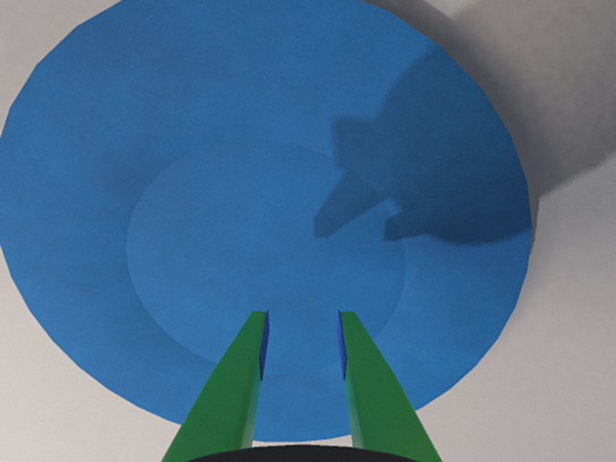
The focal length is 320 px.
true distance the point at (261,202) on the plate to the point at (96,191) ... 0.073 meters
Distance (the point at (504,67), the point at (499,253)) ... 0.078 meters
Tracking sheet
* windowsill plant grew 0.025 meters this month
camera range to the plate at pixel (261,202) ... 0.147 meters
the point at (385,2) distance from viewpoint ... 0.115 meters
